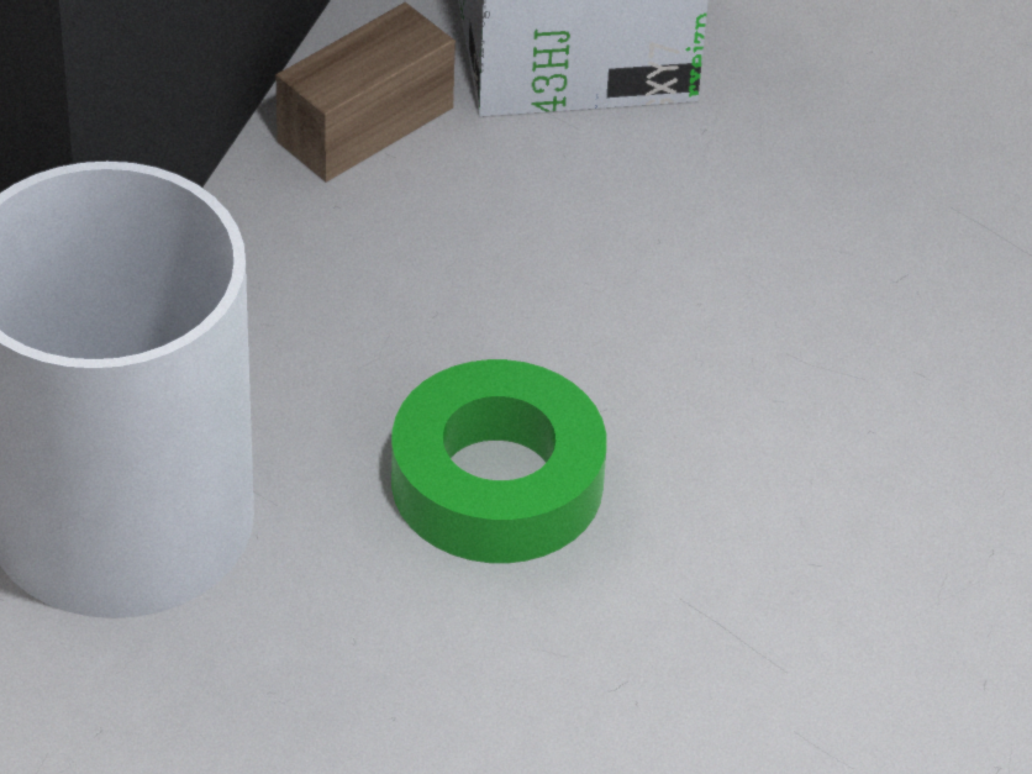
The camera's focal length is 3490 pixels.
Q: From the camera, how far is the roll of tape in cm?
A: 96.9
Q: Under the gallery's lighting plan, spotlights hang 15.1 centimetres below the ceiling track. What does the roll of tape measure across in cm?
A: 6
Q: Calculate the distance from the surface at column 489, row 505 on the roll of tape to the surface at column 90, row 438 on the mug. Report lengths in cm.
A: 12.2
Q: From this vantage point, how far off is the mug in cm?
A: 91
